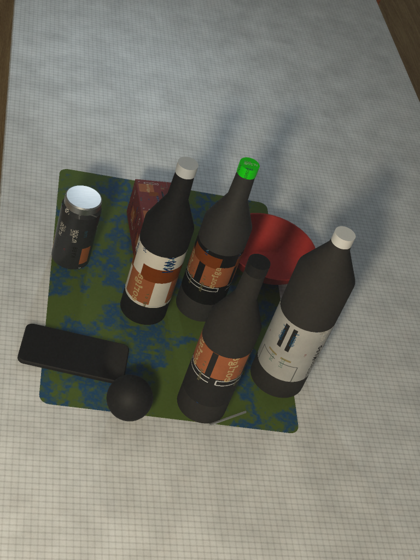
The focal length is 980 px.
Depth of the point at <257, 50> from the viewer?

7.4 feet

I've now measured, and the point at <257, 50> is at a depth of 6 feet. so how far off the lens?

6 feet

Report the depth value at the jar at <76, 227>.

4.1 feet

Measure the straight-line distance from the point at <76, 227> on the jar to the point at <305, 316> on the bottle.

1 foot

